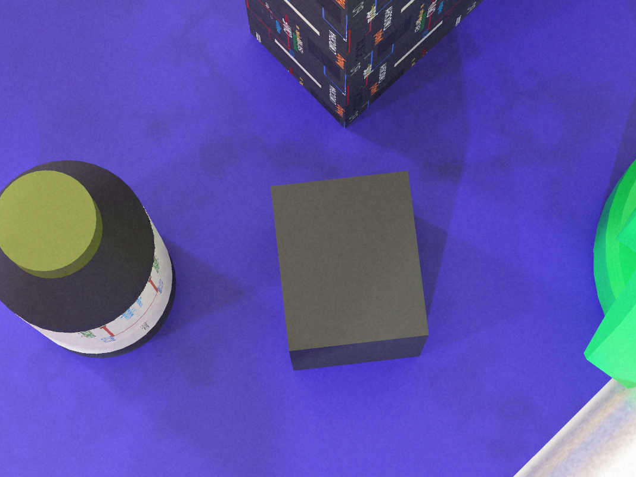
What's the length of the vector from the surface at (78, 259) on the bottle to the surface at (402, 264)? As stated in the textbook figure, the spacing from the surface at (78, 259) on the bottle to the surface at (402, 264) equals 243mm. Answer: 243mm
